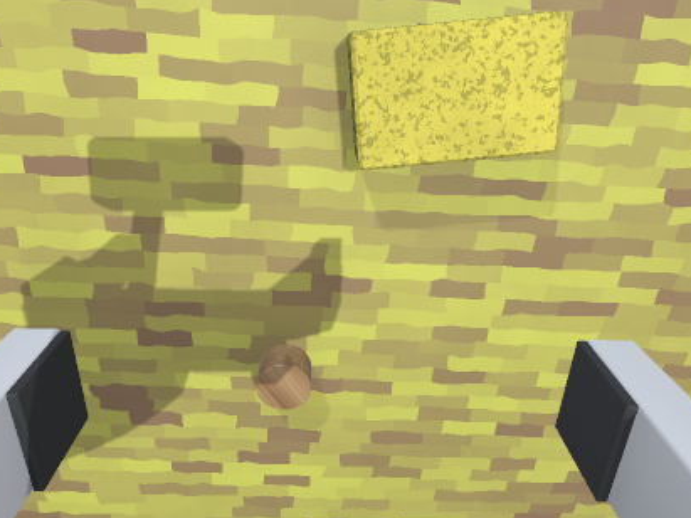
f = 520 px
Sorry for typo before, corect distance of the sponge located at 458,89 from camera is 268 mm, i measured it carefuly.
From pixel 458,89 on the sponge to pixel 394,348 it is 179 mm.
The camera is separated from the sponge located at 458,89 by 268 mm.
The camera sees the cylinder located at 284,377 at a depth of 341 mm.
